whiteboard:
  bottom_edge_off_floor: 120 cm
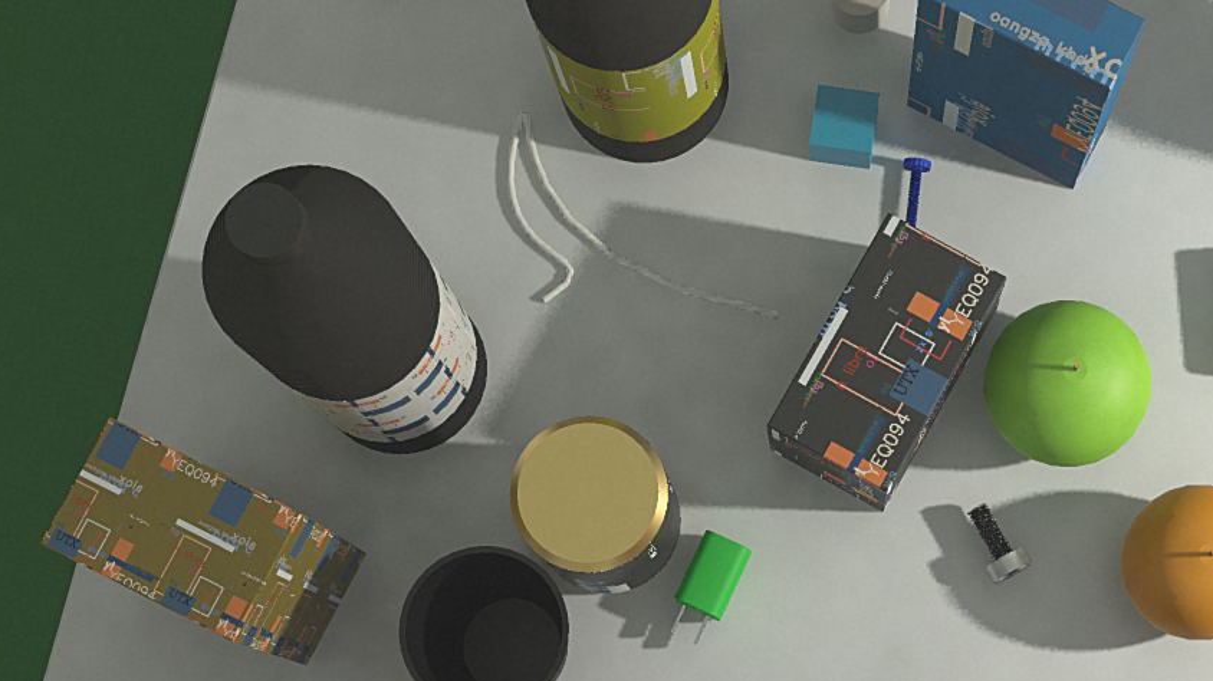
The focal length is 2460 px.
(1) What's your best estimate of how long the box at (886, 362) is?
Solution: approx. 12.9 cm
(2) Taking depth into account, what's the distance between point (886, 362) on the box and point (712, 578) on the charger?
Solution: approx. 14.2 cm
